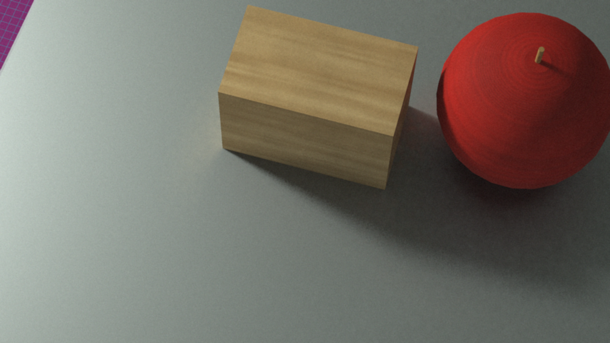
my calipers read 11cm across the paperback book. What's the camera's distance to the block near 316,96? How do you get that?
Actual size ≈ 8.4 cm
Endpoints: (224, 72), (404, 119)
Size in pixels = √((404 - 224)² + (119 - 72)²) = 186 px
Focal length ≈ 1460 px
Distance from the camera = focal length × actual size / size in pixels = 1460 × 8.4 / 186 = 65.9 cm
